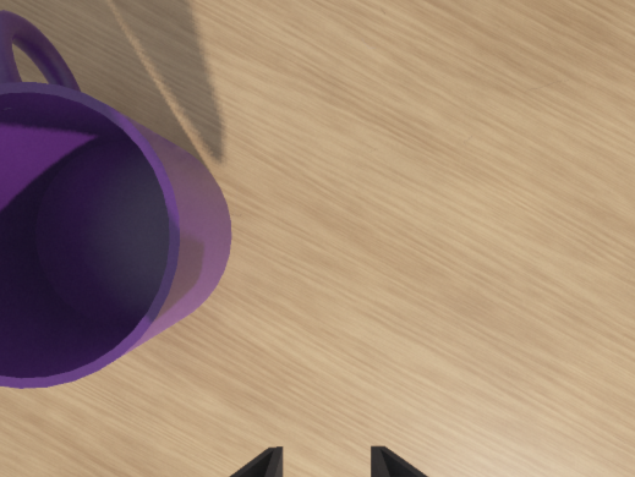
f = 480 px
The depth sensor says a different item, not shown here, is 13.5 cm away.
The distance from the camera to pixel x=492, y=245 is 21.3 cm.
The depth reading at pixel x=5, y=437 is 21.7 cm.
